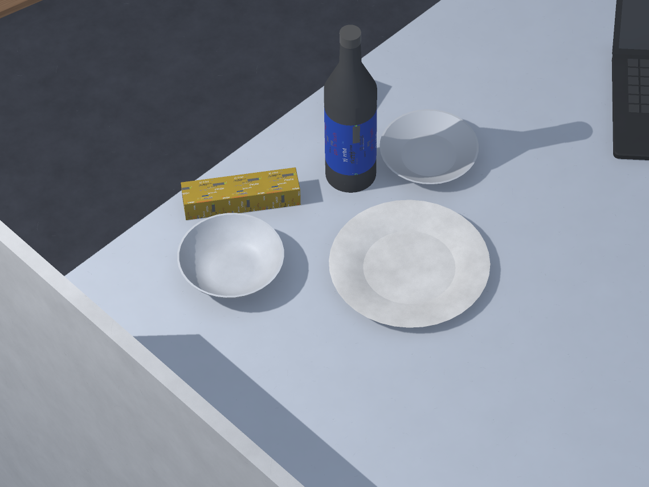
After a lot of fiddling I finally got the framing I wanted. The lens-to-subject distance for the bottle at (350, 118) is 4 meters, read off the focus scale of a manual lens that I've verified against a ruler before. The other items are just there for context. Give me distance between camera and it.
That's given as 4 meters.

